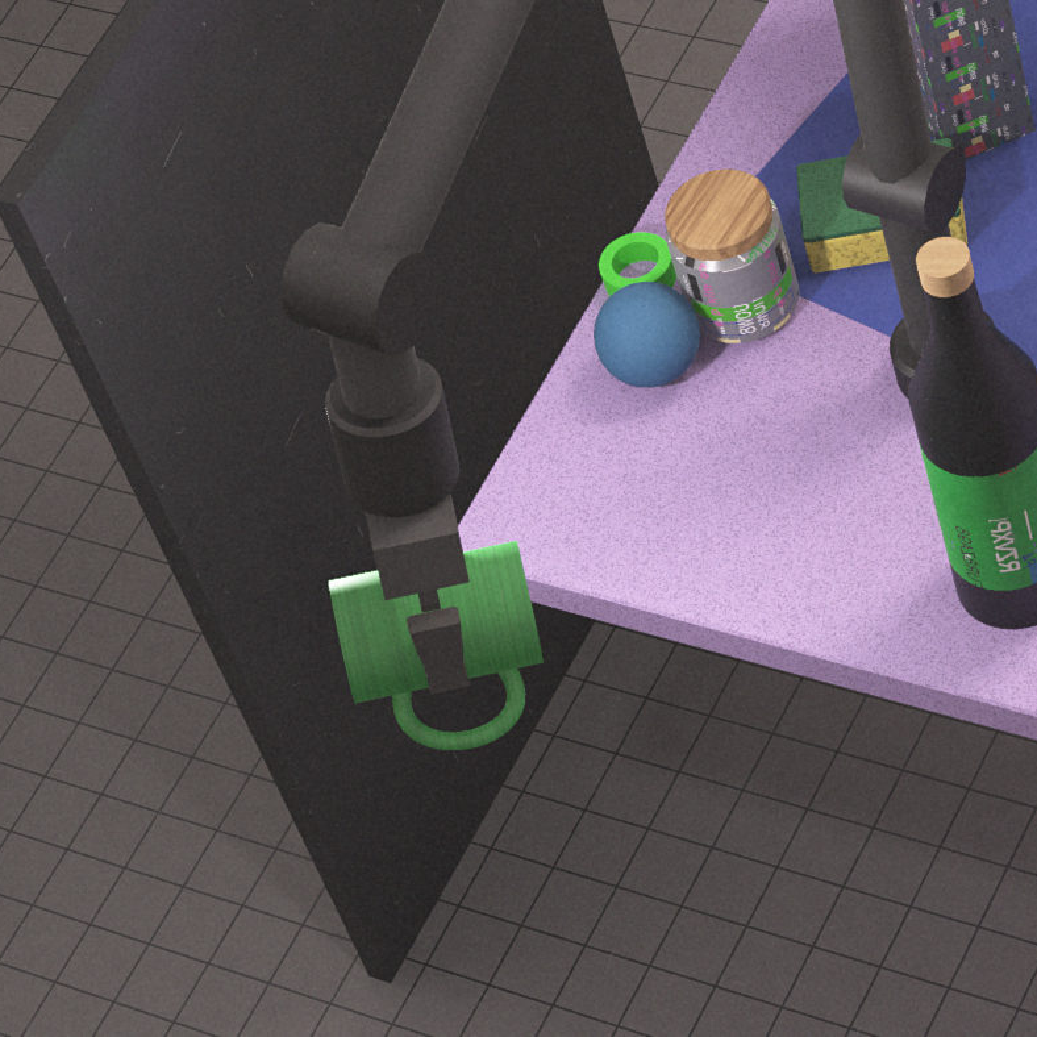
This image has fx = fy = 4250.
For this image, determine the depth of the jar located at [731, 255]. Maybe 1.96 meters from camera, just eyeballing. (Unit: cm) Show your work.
Physical size: about 7.2 cm
Edges: (677, 272), (785, 239)
Size in the image = sqrt((785 - 677)^2 + (272 - 239)^2) = 113 px
Distance = focal length * physical size / size in the image = 4250 * 7.2 / 113 = 270.8 cm
